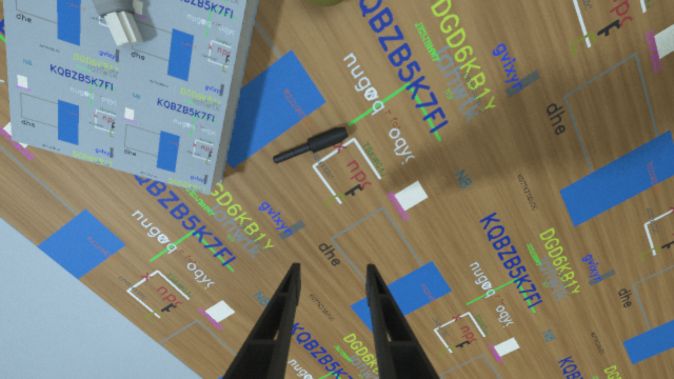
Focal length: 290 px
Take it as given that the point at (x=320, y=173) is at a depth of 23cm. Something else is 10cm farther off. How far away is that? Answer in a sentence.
That comes to 33cm.

